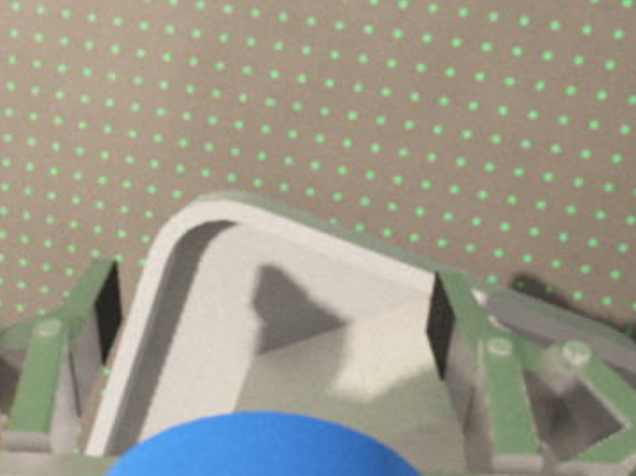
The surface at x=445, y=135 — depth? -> ~198 millimetres
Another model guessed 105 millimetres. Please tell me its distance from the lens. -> ~198 millimetres
